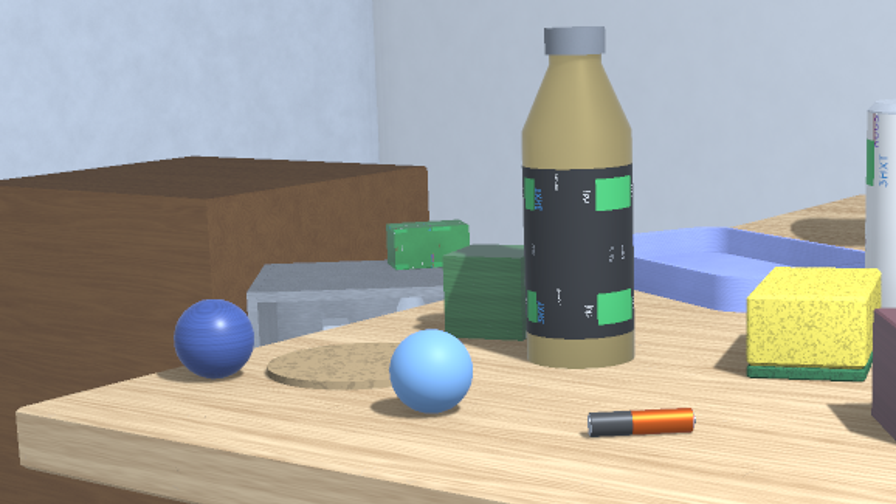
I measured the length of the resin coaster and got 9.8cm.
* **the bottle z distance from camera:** 83.7cm.
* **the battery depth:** 71.7cm.
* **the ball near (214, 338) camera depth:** 83.5cm.
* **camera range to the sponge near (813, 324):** 80.7cm.
